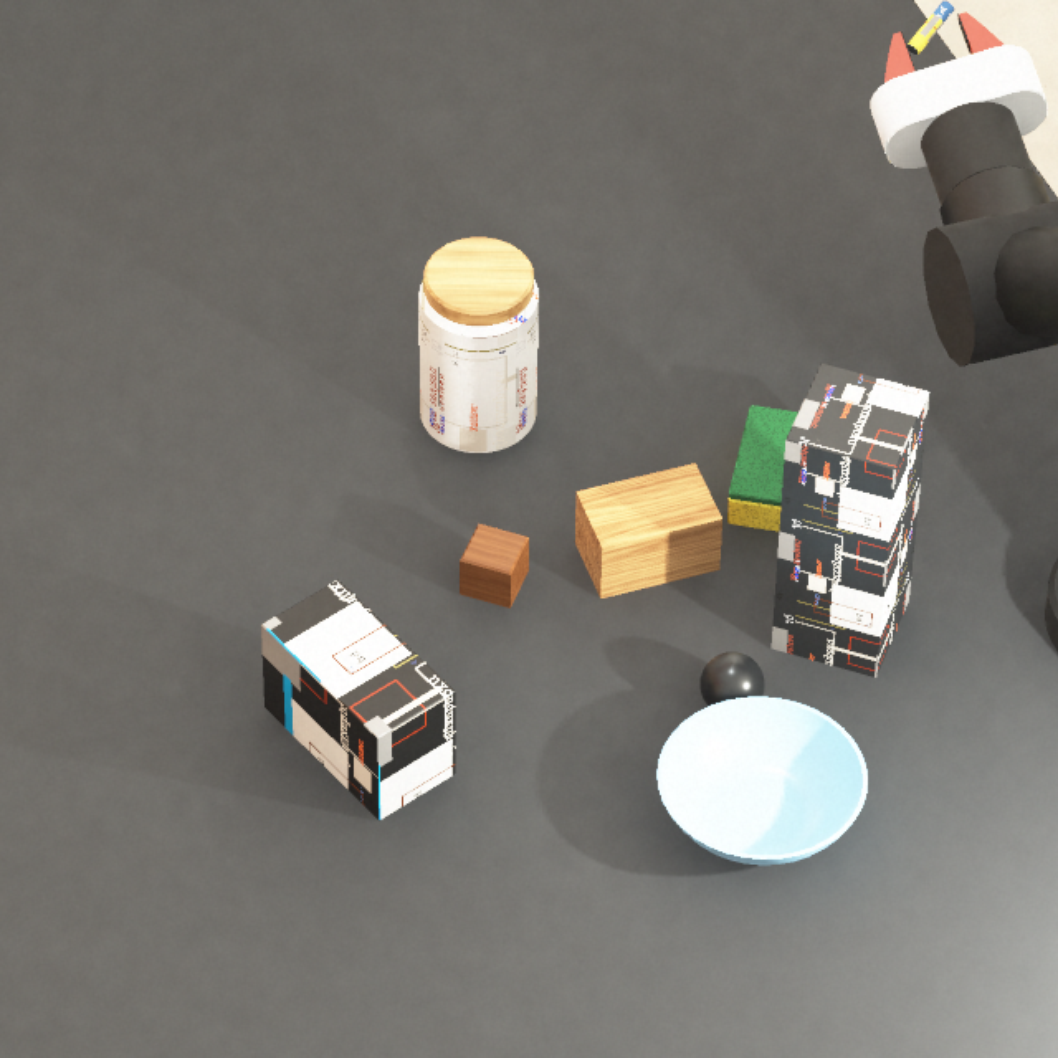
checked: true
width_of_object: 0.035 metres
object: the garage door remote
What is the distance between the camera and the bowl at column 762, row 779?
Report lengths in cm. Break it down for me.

True span ≈ 13.5 cm
Edges: (658, 780), (867, 780)
Span in pixels = 867 − 658 = 209 px
Focal length ≈ 5150 px
Distance from the camera = focal length × true span ÷ span in pixels = 5150 × 13.5 ÷ 209 = 332.7 cm
